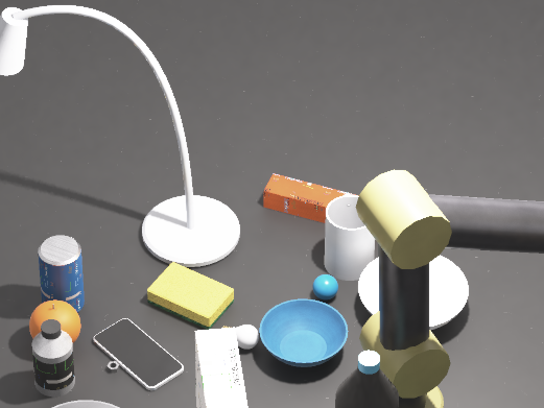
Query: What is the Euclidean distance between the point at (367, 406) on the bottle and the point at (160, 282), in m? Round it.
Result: Around 0.6 m.
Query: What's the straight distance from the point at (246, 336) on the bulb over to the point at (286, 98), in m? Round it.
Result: Around 0.6 m.
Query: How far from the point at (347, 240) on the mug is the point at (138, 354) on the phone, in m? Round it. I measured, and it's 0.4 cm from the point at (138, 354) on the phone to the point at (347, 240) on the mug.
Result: Roughly 0.4 m. The 0.4 cm figure must have the wrong number or unit.
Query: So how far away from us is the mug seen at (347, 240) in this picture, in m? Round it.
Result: Around 4.1 m.
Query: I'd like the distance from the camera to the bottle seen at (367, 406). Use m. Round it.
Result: Around 3.6 m.
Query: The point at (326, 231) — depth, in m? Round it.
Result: Around 4.1 m.
